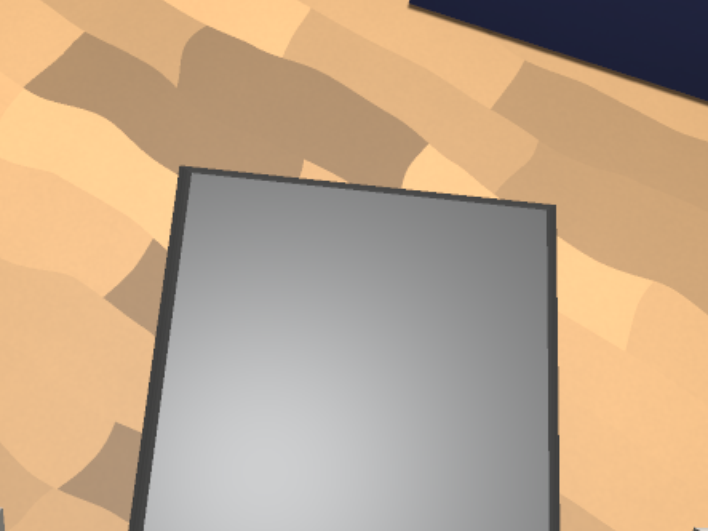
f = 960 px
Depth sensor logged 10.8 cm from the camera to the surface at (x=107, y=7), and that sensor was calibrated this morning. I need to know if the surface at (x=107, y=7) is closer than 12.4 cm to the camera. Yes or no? Yes
